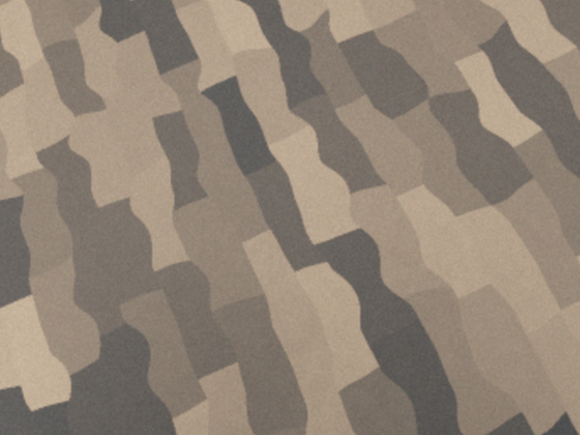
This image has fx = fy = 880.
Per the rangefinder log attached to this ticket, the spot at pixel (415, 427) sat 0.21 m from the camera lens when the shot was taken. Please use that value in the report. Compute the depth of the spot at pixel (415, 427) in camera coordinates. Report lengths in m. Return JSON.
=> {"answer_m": 0.21}
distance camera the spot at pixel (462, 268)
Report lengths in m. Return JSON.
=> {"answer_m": 0.232}
